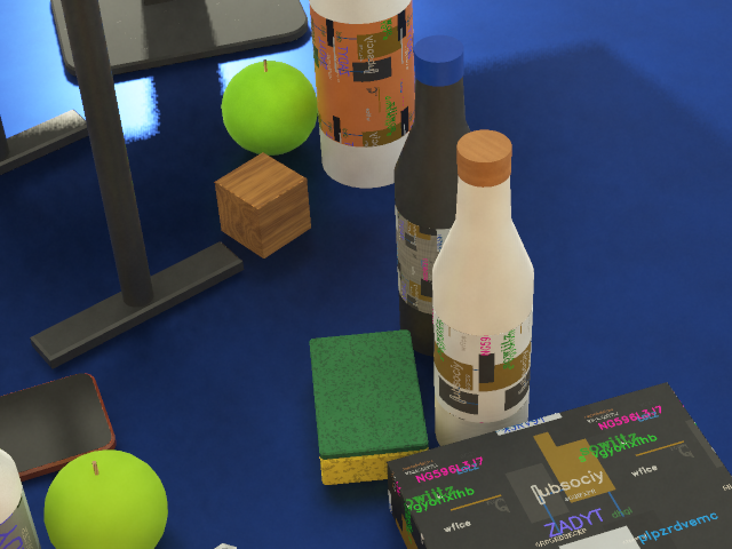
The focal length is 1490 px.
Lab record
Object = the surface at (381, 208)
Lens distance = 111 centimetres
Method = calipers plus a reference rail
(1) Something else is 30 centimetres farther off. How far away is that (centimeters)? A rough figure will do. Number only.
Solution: 141
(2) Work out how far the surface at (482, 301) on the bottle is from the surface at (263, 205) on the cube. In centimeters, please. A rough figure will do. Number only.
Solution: 26
